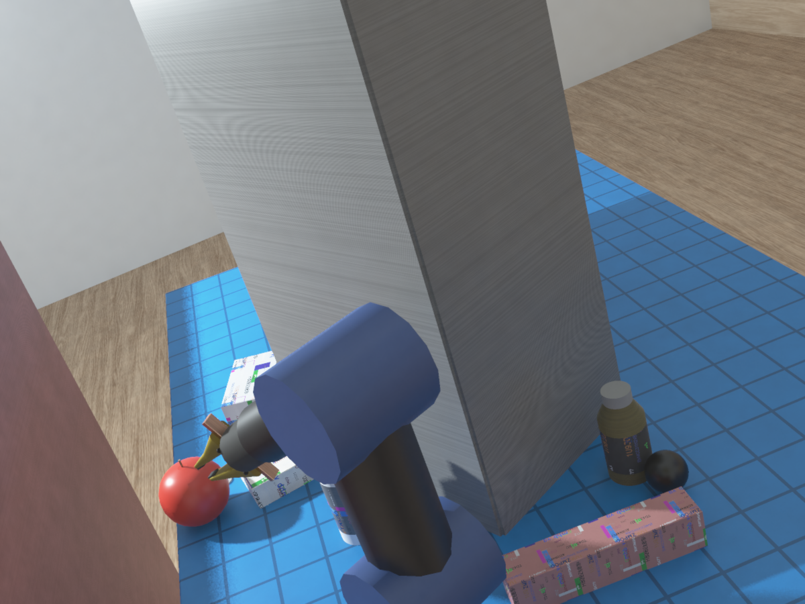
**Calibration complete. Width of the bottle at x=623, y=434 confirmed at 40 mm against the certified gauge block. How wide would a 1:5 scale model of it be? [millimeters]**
That would be 8 mm.

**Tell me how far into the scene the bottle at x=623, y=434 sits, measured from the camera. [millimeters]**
768 mm from the camera.

